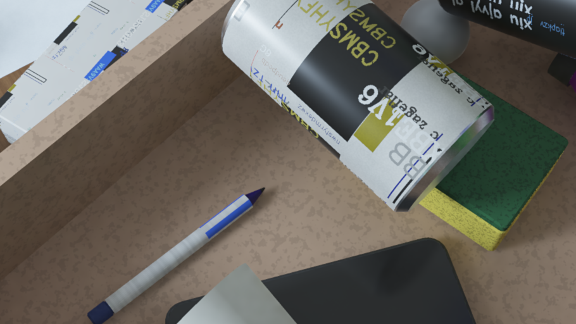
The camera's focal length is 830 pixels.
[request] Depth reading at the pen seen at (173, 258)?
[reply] 42.4 centimetres
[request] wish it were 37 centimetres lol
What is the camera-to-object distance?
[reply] 42.4 centimetres
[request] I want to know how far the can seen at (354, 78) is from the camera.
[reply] 36.3 centimetres
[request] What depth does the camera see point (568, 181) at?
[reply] 45.3 centimetres
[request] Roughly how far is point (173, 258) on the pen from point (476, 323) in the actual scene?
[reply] 15.6 centimetres
